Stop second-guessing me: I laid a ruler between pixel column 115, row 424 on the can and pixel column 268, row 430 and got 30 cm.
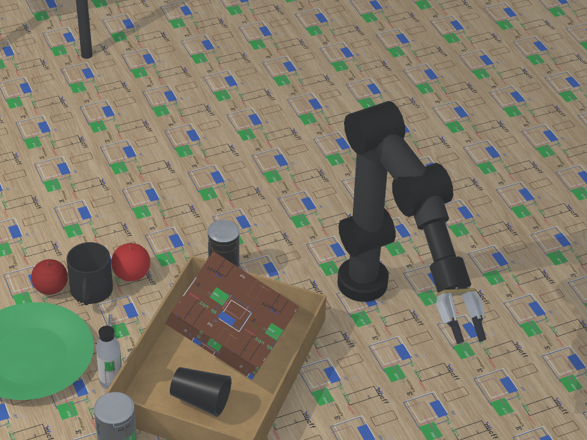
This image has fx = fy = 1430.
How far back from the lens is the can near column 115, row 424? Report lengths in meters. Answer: 2.61 m
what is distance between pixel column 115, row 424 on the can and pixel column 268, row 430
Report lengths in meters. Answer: 0.3 m
